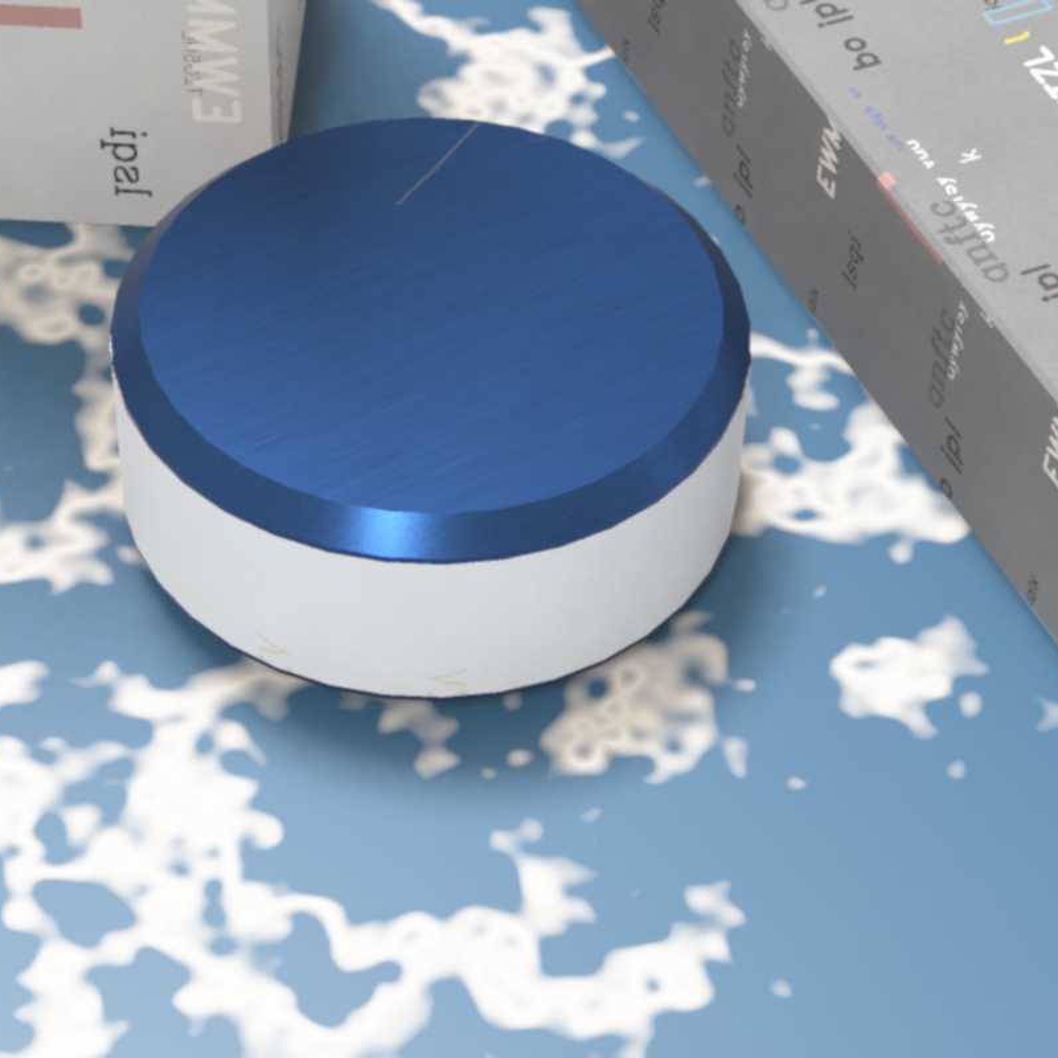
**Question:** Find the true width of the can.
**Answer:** Roughly 3.2 inches

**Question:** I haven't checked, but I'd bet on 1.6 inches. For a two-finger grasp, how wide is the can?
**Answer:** Roughly 3.2 inches

